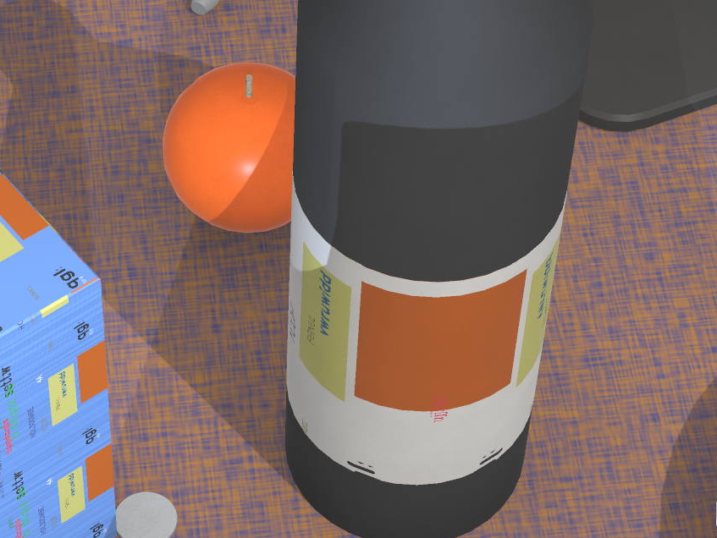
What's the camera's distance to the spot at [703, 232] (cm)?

It's 102.8 cm away.

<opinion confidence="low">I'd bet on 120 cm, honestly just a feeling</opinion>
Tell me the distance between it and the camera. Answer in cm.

Close to 102.8 cm.

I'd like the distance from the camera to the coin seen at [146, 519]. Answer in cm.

Roughly 93.5 cm.

